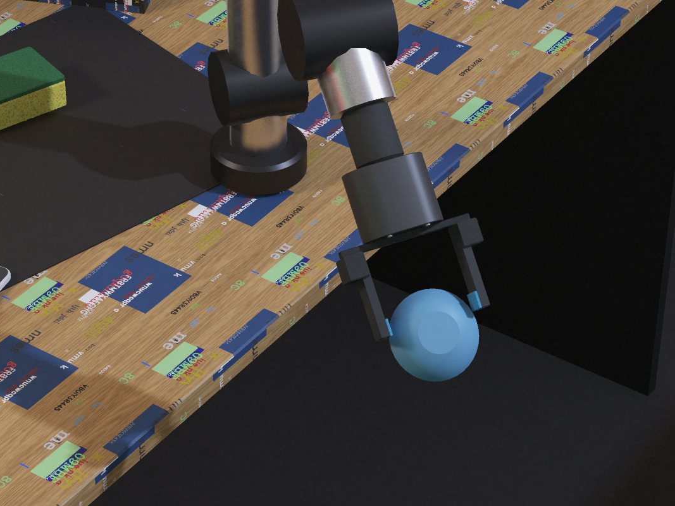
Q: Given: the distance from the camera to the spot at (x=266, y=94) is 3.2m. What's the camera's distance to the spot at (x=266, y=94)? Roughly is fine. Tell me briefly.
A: Depth: 3.2m.
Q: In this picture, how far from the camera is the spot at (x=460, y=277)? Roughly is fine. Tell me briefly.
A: Depth: 4.5m.
